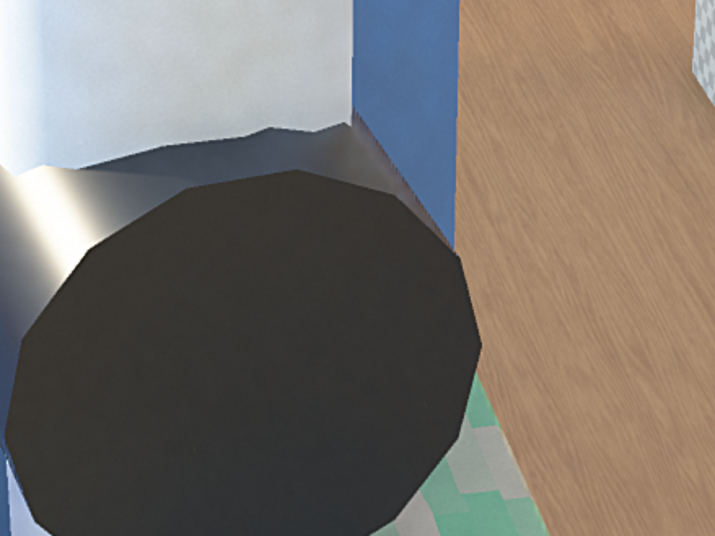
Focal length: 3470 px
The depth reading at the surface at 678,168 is 281 cm.
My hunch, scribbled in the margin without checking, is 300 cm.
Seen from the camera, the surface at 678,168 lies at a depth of 281 cm.
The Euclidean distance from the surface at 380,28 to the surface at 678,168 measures 182.4 cm.
